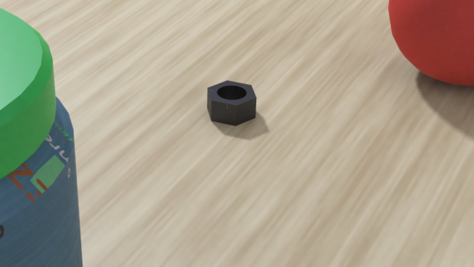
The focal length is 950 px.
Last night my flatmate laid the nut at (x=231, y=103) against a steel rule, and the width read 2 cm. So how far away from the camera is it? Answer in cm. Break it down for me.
True size = 2.0 cm (from the question)
Edges: (207, 102), (255, 104)
Apparent size = √((255 − 207)² + (104 − 102)²) = 48 px
Distance from the camera = focal length × true size ÷ apparent size = 950 × 2.0 ÷ 48 = 39.6 cm
